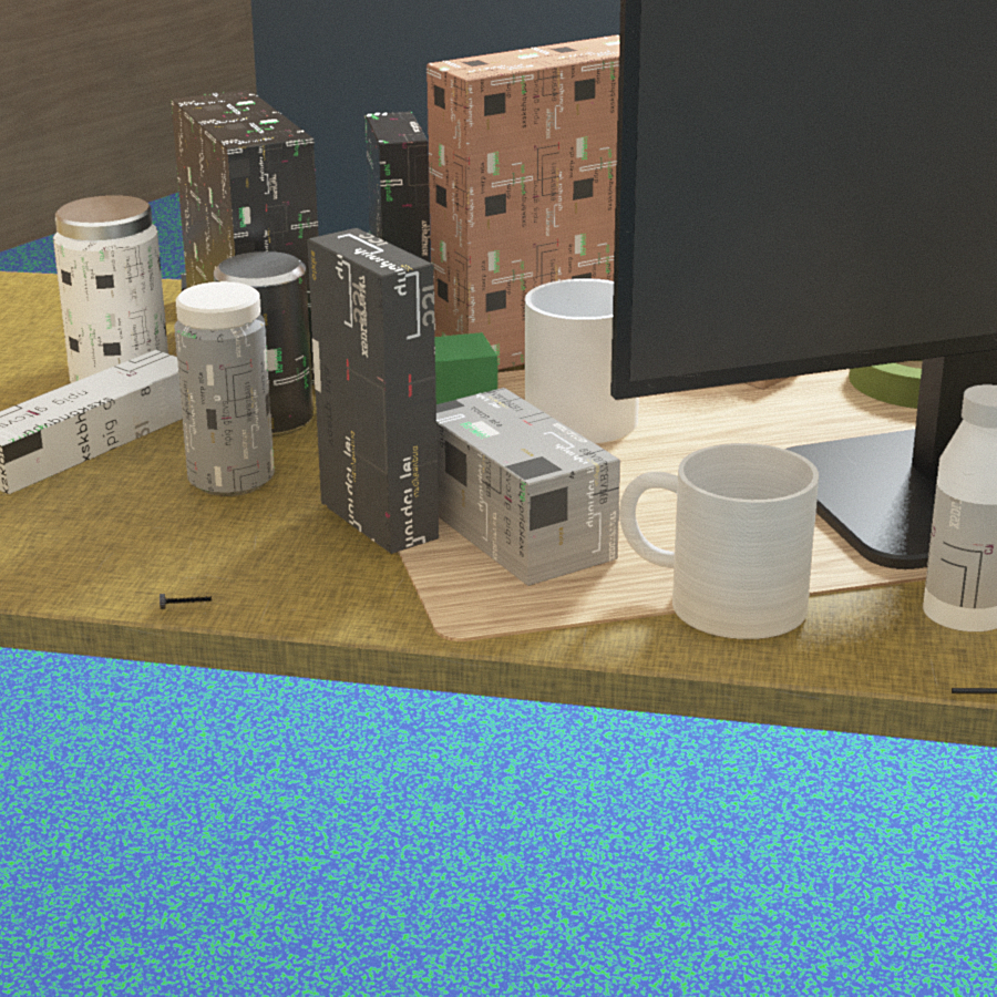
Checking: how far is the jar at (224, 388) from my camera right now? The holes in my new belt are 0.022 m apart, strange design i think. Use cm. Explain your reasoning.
Actual size ≈ 5.8 cm
Opposite edges: (181, 393), (268, 385)
Size in the image = √((268 − 181)² + (393 − 385)²) = 87 px
Focal length ≈ 1830 px
Depth = focal length × actual size ÷ size in the image = 1830 × 5.8 ÷ 87 = 122.0 cm
